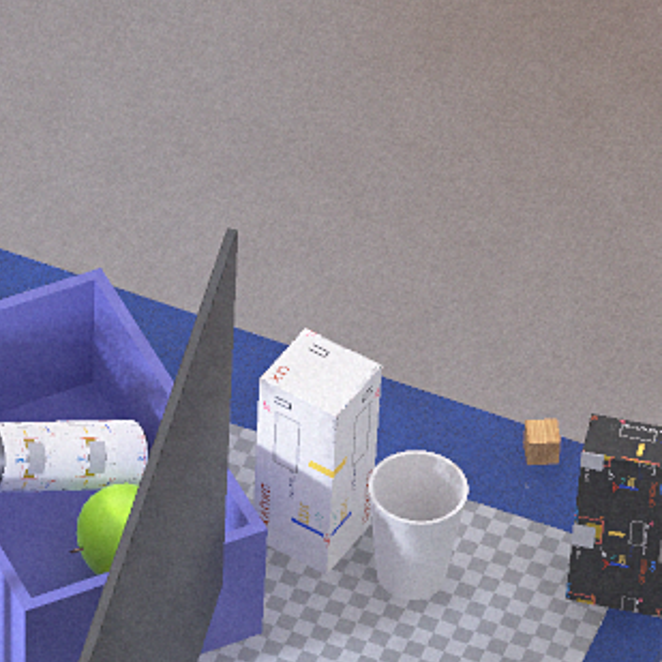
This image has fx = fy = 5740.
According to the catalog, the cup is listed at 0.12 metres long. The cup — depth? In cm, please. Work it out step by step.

Actual size ≈ 12.0 cm (from the question)
Opposite edges: (417, 450), (417, 598)
Size in pixels = 598 − 450 = 148 px
Distance from the camera = focal length × actual size ÷ size in pixels = 5740 × 12.0 ÷ 148 = 465.4 cm
